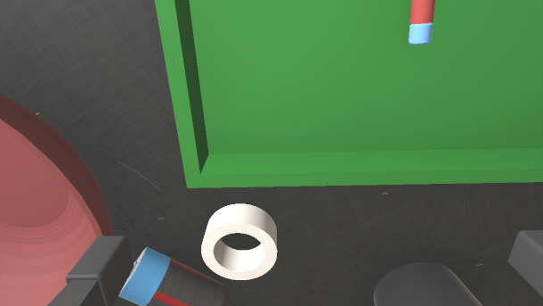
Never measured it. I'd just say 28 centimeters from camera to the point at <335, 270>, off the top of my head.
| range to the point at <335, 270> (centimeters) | 22.5 |
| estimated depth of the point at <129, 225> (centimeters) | 20.8 |
